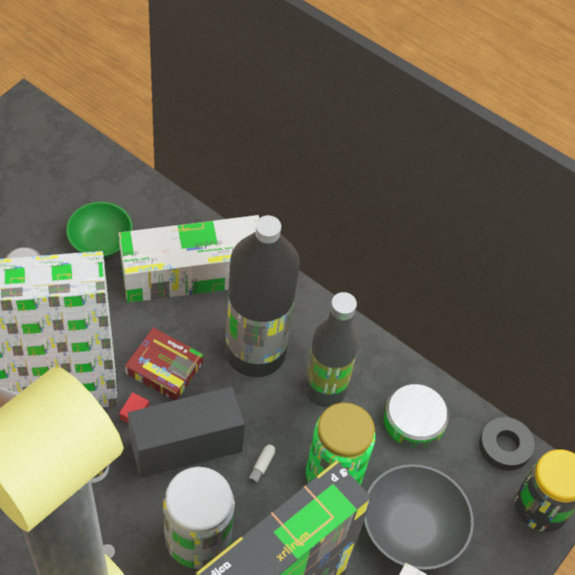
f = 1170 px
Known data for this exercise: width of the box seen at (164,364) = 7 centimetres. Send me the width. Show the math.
True span = 7.0 cm (given)
No estimate is needed, so the answer is 7.0 cm.
